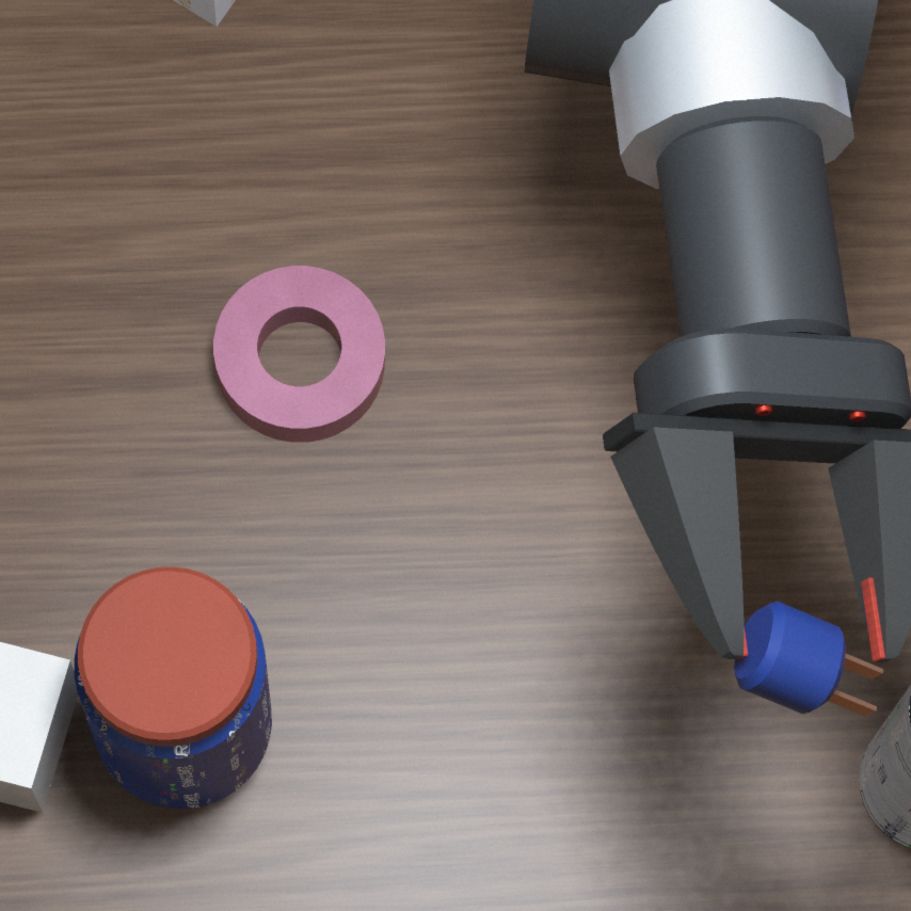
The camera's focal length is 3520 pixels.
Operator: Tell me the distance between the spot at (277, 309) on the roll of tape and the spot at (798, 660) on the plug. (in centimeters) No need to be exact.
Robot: roughly 36 cm
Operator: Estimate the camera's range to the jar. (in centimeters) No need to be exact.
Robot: roughly 119 cm
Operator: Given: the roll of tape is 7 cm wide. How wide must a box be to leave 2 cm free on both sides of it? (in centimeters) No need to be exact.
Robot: 11 cm
